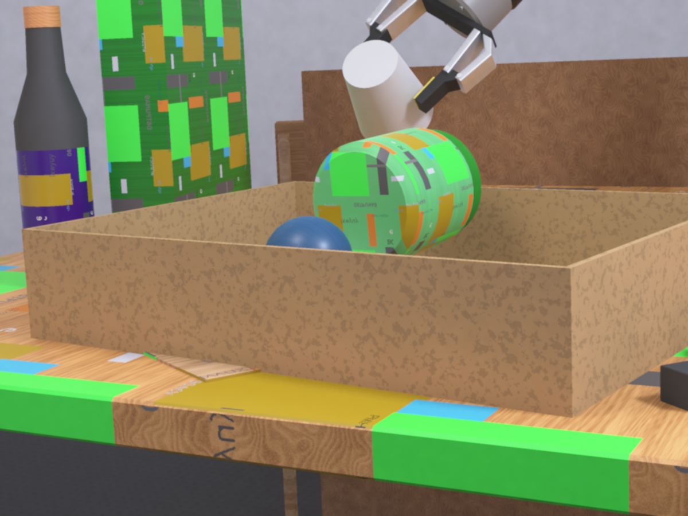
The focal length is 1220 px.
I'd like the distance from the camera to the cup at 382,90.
105.3 cm

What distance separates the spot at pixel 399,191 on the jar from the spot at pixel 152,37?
31.5 cm

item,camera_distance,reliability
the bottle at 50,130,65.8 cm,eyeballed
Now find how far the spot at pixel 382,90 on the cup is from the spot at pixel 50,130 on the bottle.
28.2 cm

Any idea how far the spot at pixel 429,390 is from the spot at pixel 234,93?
59.8 cm

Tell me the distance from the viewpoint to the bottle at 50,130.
99 cm

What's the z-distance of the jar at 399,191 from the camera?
80.8 cm

